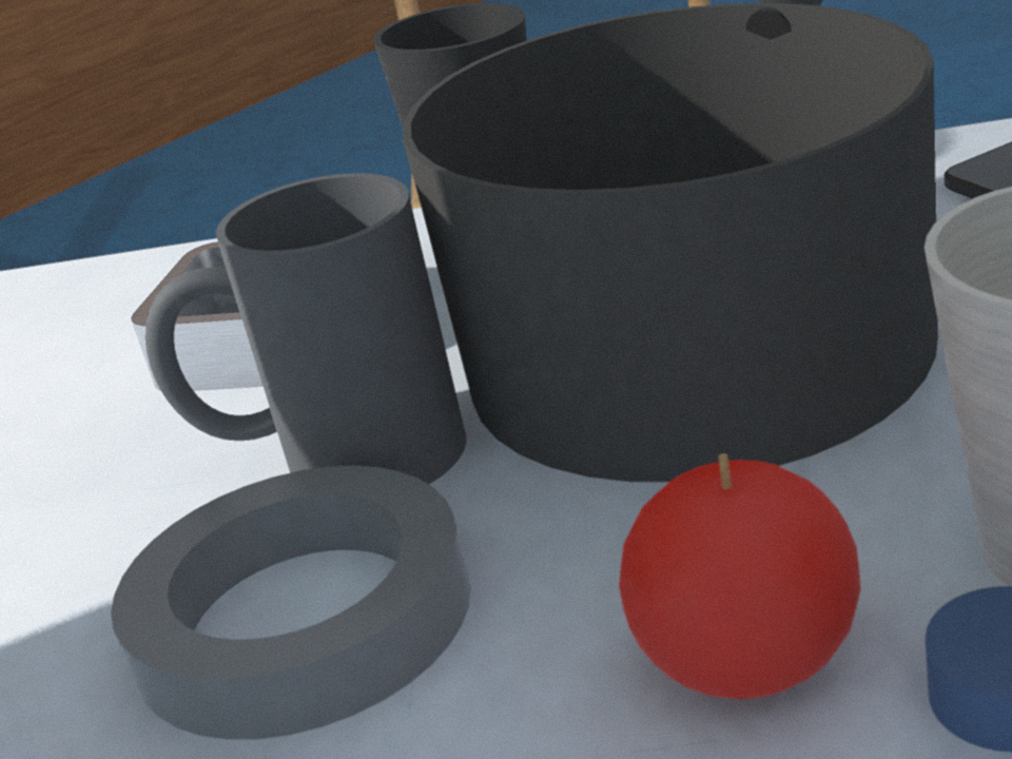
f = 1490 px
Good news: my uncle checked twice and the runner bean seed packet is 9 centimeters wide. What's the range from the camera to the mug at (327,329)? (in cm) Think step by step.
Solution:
True size ≈ 10.4 cm
Edges: (156, 382), (436, 315)
Size in pixels = √((436 − 156)² + (382 − 315)²) = 288 px
Distance from the camera = focal length × true size / size in pixels = 1490 × 10.4 / 288 = 53.8 cm
